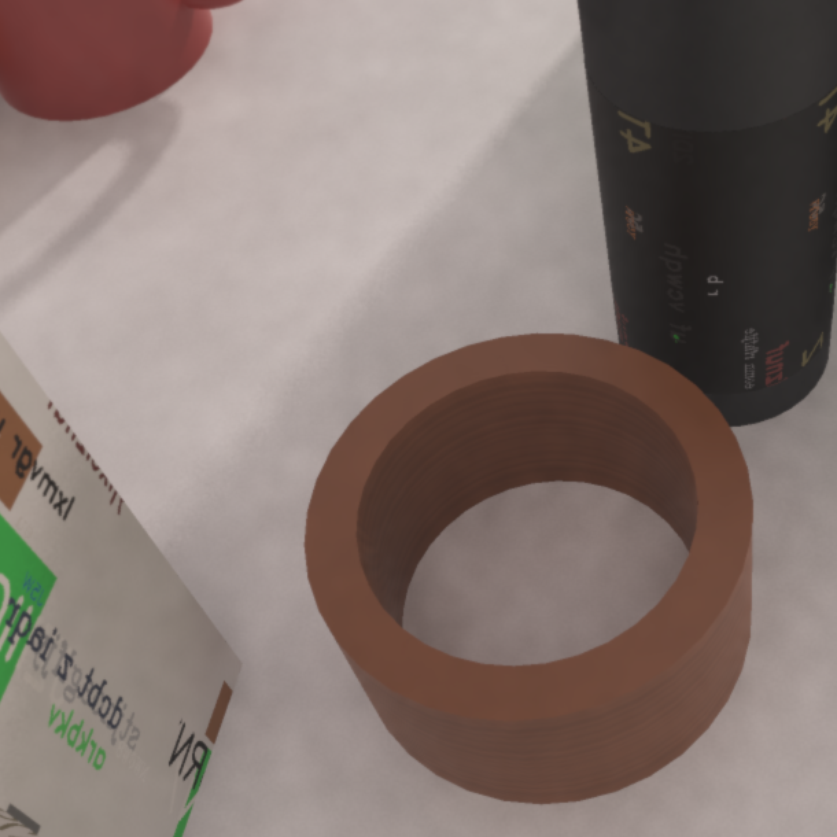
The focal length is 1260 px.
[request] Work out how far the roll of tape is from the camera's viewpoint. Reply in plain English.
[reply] Roughly 323 millimetres.
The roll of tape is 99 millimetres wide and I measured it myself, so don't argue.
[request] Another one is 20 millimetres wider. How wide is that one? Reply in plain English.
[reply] Going by the figure you gave, it's 119 millimetres.
